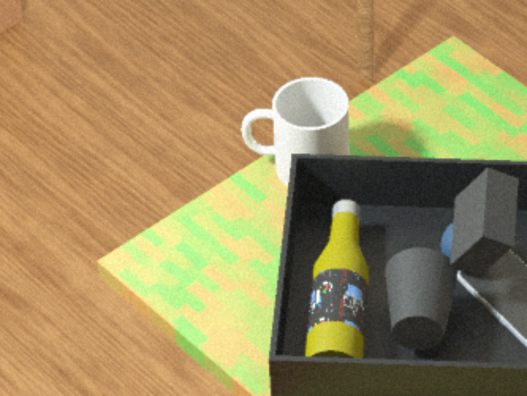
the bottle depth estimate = 2.55 meters
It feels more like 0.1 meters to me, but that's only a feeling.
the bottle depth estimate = 2.55 meters
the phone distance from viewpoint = 2.61 meters
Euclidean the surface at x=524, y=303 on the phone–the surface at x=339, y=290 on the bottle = 0.21 meters
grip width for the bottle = 0.06 meters
